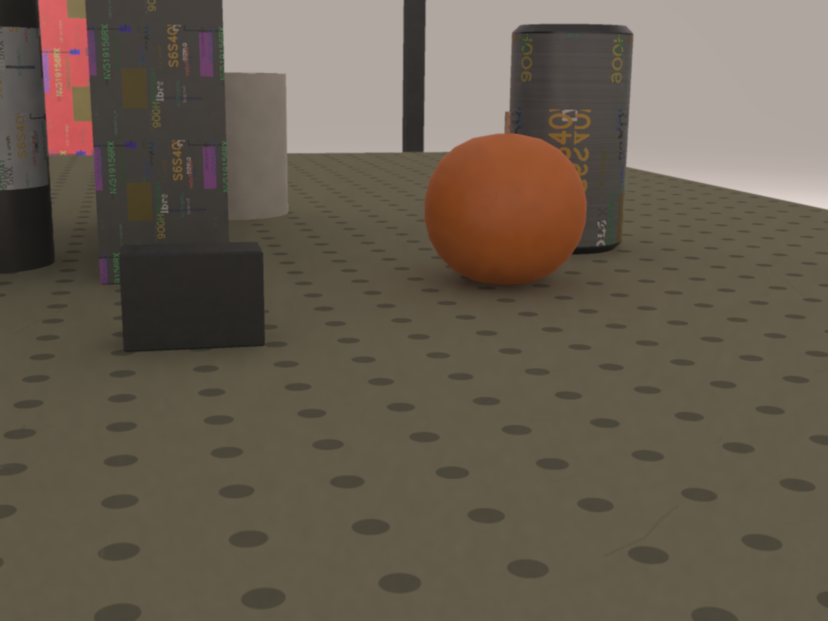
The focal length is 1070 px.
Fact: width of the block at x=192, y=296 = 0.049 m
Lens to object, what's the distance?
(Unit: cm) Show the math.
Physical span ≈ 4.9 cm (given)
Edge pixels: (121, 298), (264, 292)
Span in the image = √((264 - 121)² + (298 - 292)²) = 143 px
Depth = focal length × physical span / span in the image = 1070 × 4.9 / 143 = 36.7 cm
